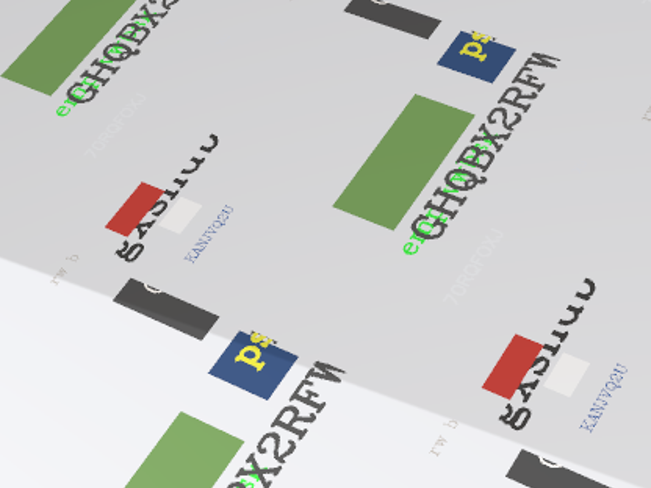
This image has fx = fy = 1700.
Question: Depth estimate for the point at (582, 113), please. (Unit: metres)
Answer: 0.216 m

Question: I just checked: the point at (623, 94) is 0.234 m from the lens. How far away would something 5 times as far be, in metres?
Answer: 1.17 m

